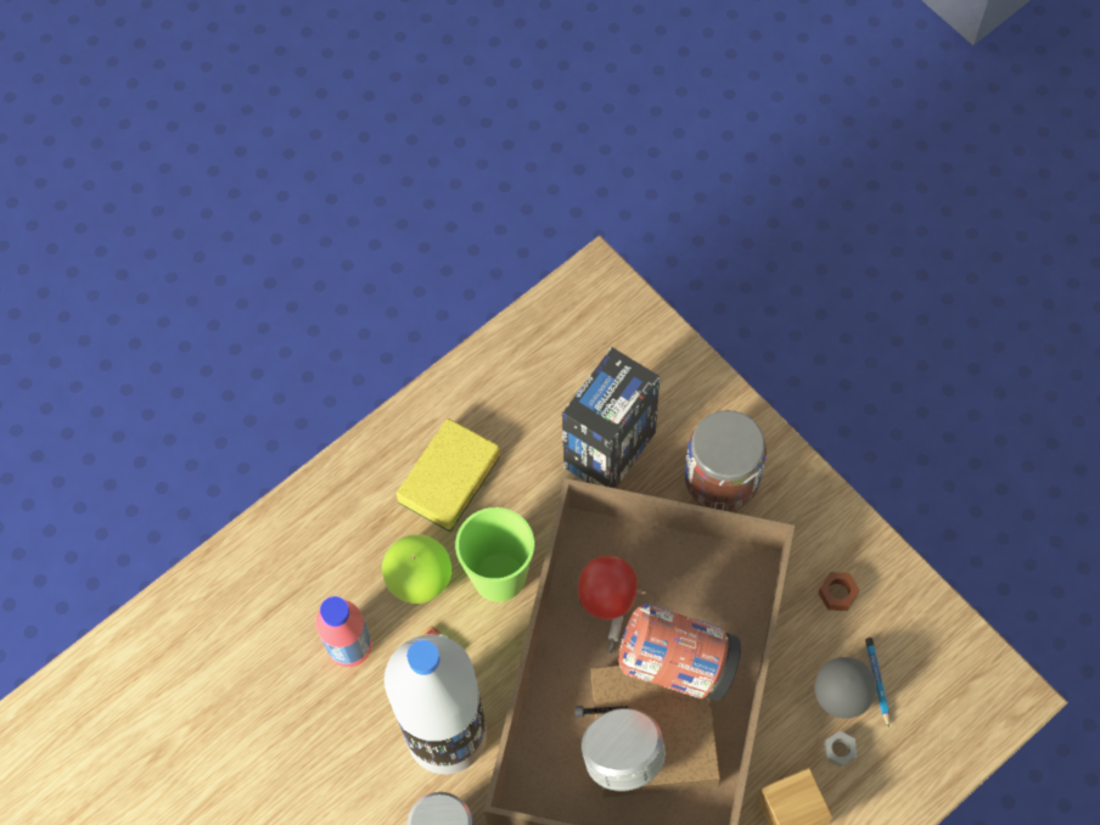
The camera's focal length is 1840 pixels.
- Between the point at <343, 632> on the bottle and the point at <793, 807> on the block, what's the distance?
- Just about 0.51 meters.
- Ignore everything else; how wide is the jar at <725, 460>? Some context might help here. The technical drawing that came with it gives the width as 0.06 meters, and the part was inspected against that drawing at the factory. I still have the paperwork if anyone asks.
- 0.06 meters wide.
